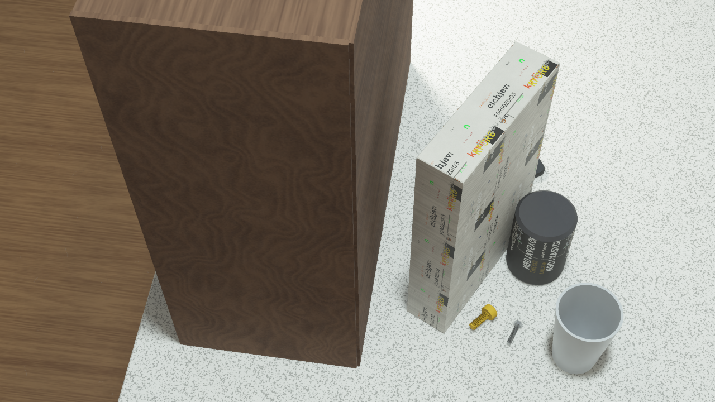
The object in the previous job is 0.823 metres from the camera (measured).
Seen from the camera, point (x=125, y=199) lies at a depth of 2.168 metres.
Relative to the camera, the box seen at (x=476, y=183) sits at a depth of 1.035 metres.
